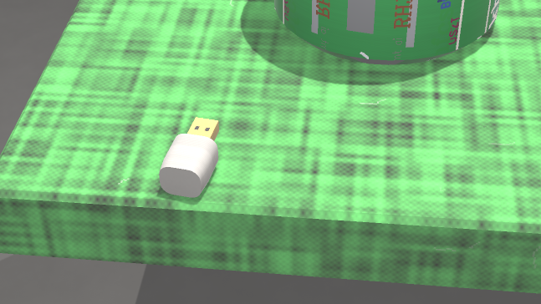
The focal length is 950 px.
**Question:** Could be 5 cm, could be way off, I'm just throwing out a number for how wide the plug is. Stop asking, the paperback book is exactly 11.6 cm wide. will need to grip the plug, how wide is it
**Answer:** 1.5 cm

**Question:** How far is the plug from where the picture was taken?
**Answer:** 29.9 cm

